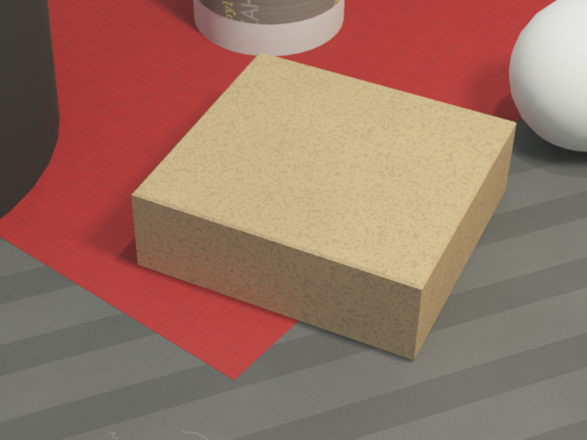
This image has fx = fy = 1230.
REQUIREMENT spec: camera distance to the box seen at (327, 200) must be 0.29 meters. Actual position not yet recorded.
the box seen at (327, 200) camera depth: 0.382 meters
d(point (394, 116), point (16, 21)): 0.128 meters
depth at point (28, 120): 0.418 meters
